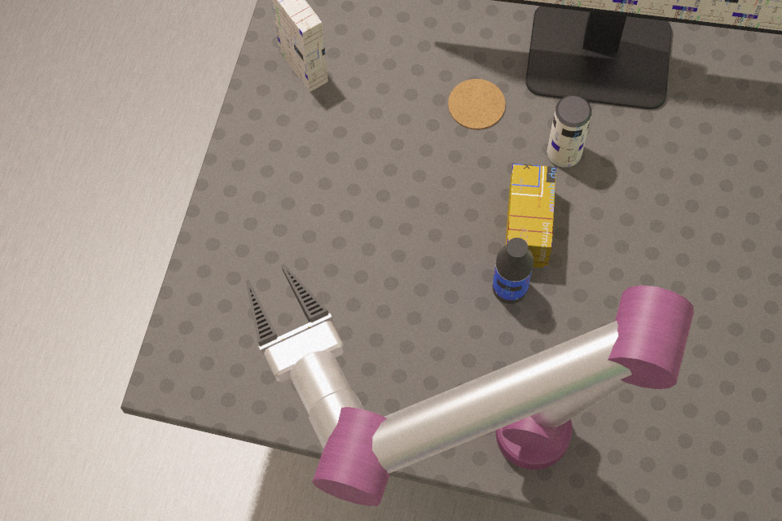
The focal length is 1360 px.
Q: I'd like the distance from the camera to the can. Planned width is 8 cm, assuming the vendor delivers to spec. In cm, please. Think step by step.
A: Actual size ~ 5.1 cm
Edges: (551, 127), (585, 135)
Size in pixels = sqrt((585 - 551)**2 + (135 - 127)**2) = 35 px
Depth = focal length * actual size / size in pixels = 1360 * 5.1 / 35 = 198.2 cm
